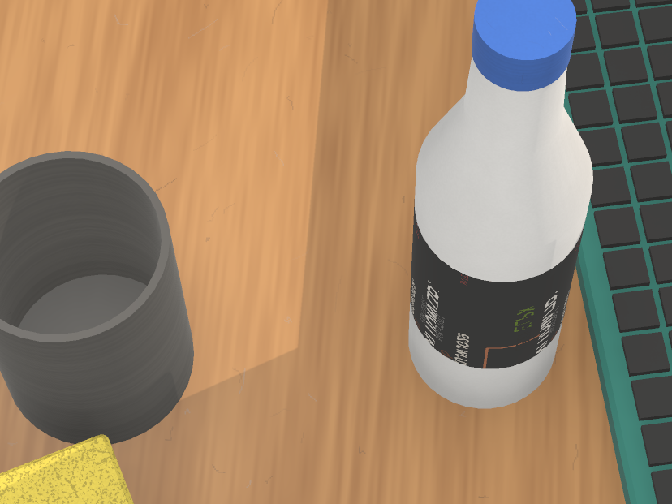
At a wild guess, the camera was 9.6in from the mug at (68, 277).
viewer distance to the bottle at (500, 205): 23.3in
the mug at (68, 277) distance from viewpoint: 29.5in
